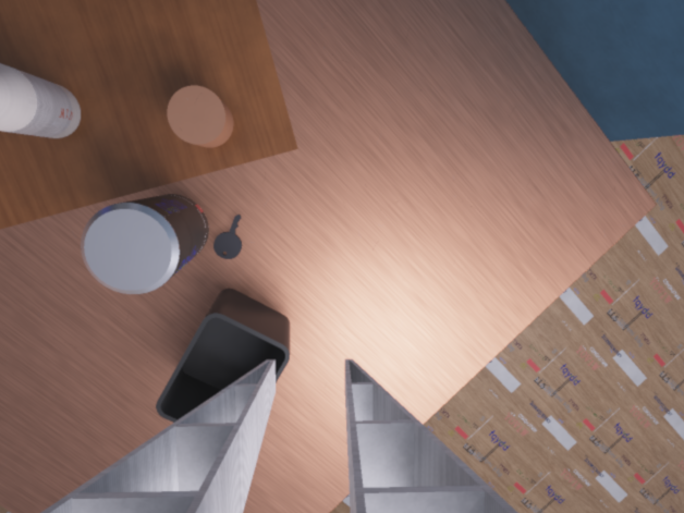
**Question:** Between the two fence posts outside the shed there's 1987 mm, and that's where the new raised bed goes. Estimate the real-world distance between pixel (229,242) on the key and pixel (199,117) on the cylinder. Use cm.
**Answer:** 12.3 cm

